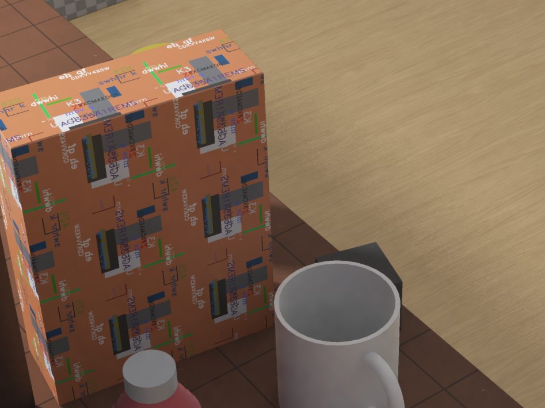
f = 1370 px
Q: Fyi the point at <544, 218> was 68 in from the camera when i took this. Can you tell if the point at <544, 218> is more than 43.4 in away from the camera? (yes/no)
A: yes
